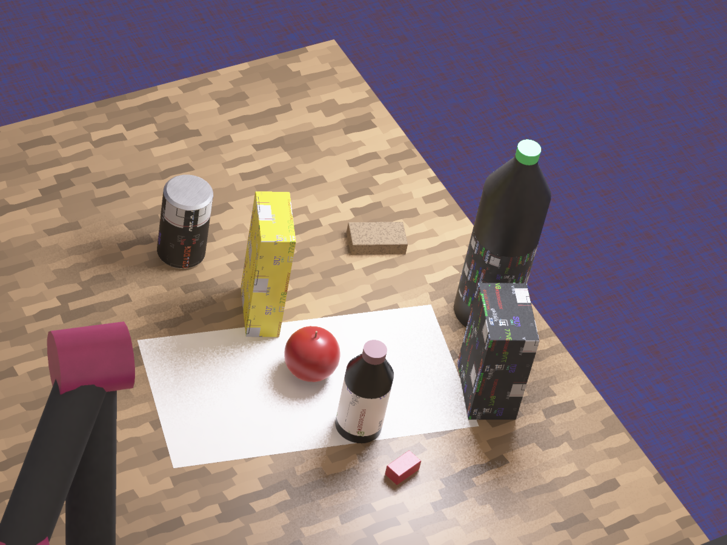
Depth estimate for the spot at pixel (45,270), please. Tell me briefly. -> 306 cm from the camera.
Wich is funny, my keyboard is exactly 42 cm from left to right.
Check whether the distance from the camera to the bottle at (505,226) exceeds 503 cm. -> no
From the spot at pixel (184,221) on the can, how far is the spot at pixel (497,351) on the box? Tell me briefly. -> Close to 46 cm.
